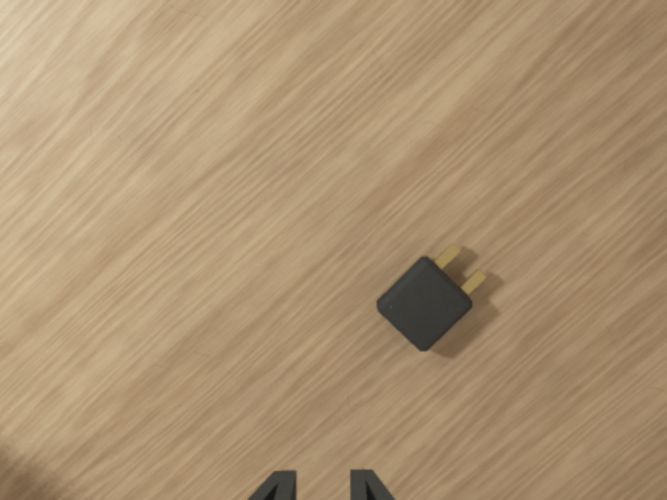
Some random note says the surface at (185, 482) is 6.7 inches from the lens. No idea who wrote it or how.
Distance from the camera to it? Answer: approx. 15.7 inches
